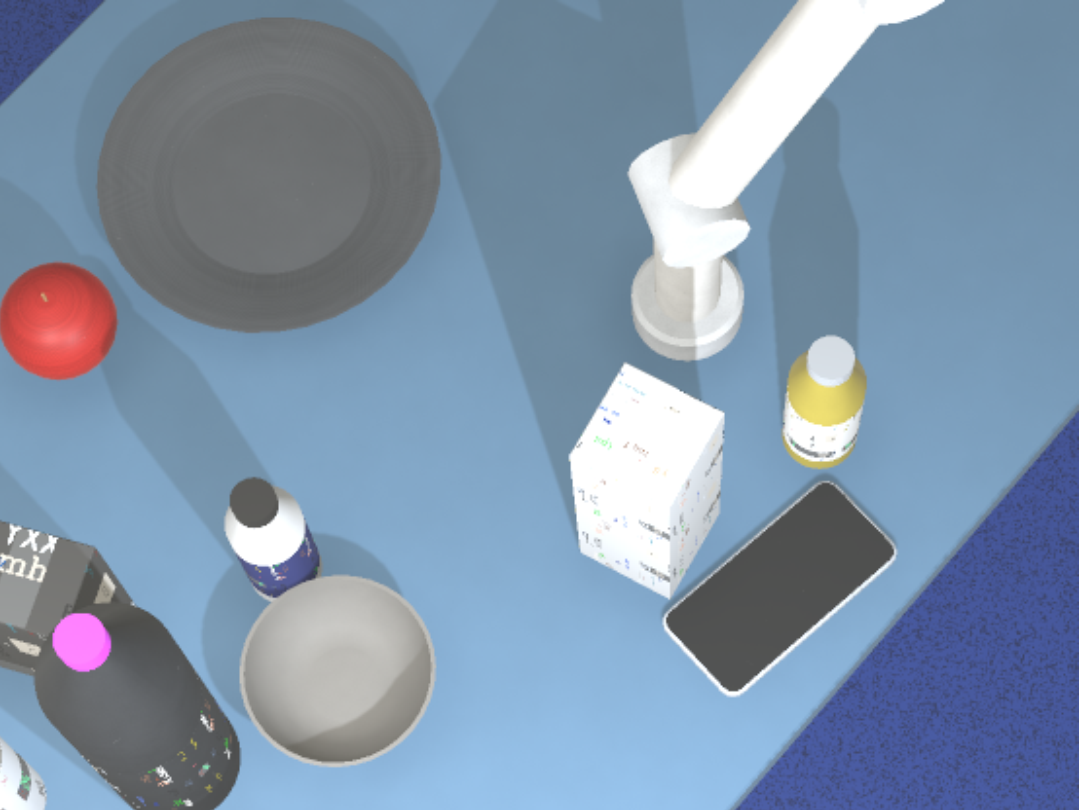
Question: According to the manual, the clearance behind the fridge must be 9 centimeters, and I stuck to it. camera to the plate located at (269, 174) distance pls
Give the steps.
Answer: Actual size ~ 24.8 cm
Opposite edges: (98, 175), (439, 175)
Apparent size = 439 - 98 = 341 px
Focal length ~ 2640 px
Distance from the camera = focal length * actual size / apparent size = 2640 * 24.8 / 341 = 192.0 cm
